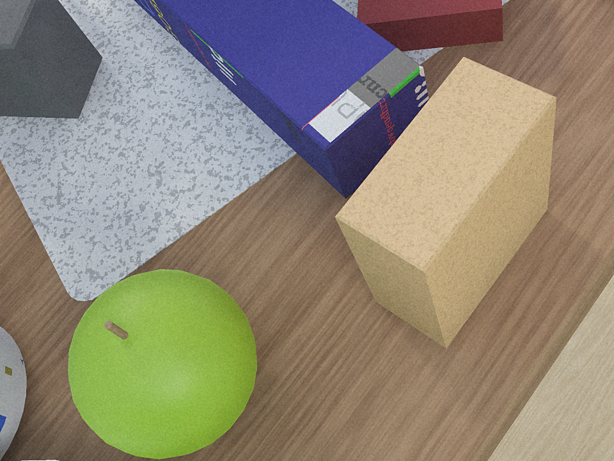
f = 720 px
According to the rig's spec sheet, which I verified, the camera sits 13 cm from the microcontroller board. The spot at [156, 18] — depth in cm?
35.4
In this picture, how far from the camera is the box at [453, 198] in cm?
19.7
